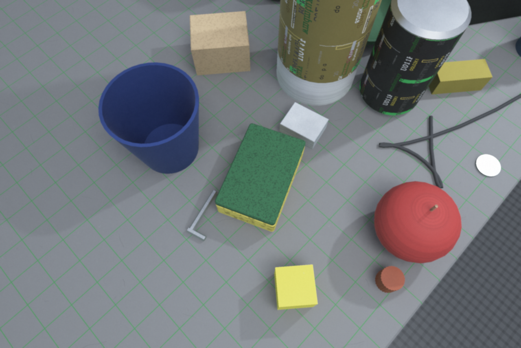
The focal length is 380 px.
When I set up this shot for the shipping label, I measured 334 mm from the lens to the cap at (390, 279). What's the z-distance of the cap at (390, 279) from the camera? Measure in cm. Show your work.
Distance = 33.4 cm, as given
No estimate is needed, so the answer is 33.4 cm.
